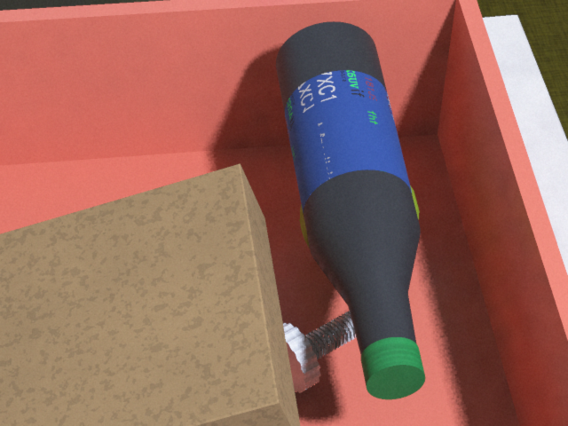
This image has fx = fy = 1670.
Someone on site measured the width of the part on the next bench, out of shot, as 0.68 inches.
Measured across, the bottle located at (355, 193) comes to 2 inches.
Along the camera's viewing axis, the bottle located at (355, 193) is 34 inches out.
